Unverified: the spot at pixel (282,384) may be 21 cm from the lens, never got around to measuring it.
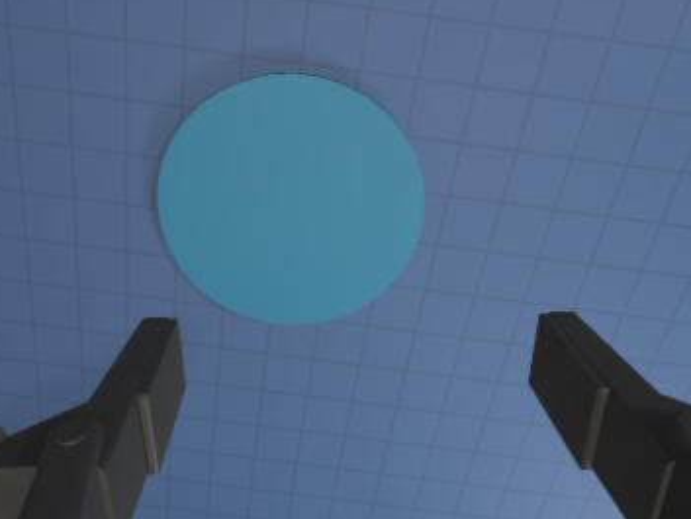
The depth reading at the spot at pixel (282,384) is 25 cm.
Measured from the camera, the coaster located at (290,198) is 21 cm away.
